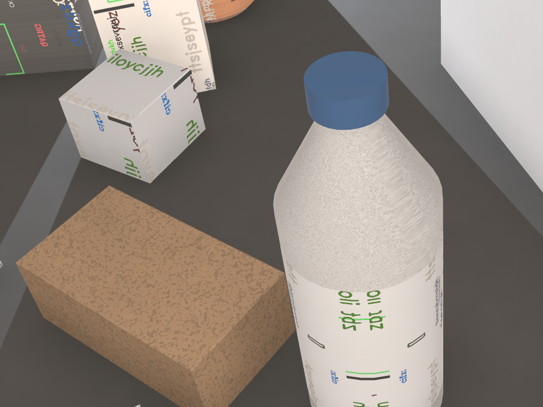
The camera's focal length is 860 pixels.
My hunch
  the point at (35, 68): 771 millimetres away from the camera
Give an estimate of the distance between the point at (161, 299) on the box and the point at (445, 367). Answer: Around 151 millimetres, point to point.
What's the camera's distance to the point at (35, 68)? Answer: Approximately 698 millimetres.
